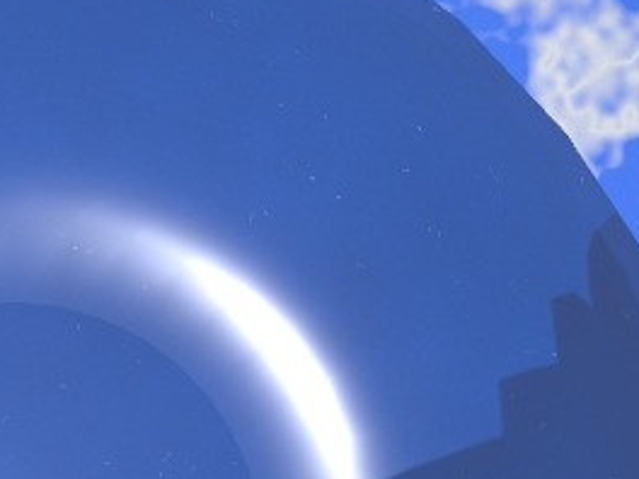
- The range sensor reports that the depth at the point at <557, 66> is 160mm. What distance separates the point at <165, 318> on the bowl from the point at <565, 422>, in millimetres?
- 65mm.
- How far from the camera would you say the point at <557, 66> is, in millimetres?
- 160mm.
